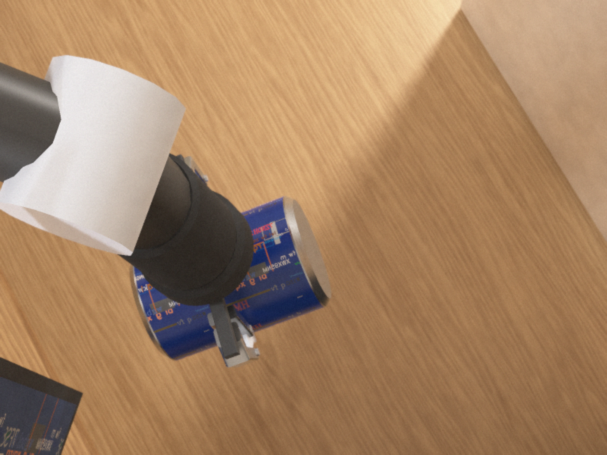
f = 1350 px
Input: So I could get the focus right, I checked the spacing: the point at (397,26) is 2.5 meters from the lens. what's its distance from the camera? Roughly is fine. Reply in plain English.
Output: 2.5 meters, as you mentioned.
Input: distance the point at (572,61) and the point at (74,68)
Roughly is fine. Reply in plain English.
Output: I get 1.41 meters.
